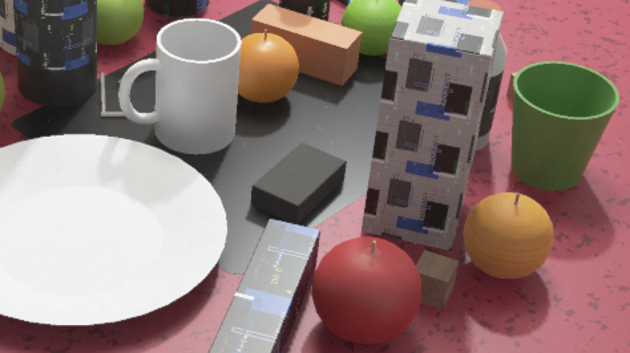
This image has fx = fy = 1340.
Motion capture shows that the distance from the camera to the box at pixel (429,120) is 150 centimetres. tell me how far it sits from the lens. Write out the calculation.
Distance from the camera ≈ 150.0 cm (from the question)
No estimate is needed, so the answer is 150.0 cm.
